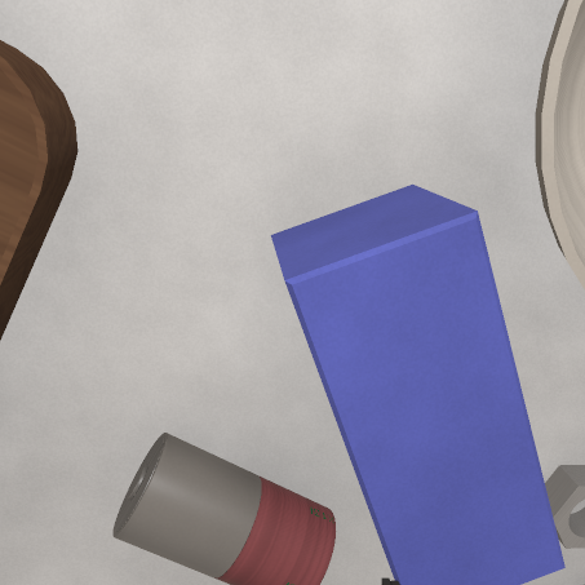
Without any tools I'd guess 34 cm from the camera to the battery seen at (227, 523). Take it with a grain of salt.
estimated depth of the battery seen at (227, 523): 18 cm
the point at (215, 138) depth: 18 cm
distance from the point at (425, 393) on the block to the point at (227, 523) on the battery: 7 cm
